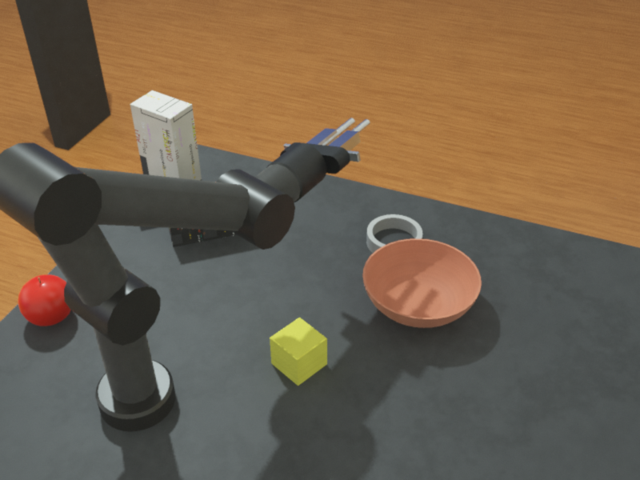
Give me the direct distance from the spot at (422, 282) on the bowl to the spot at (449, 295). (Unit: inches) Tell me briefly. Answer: ~2 inches
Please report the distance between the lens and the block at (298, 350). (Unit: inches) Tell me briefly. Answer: Roughly 41.2 inches from the viewpoint.
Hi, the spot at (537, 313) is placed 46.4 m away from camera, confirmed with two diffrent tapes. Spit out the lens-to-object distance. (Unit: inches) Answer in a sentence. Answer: 46.4 m can't be right. It looks like about 46.4 inches.
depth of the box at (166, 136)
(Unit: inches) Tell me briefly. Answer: 52.9 inches from the camera.
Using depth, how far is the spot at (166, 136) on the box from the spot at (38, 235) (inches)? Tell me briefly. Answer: approx 24.5 inches
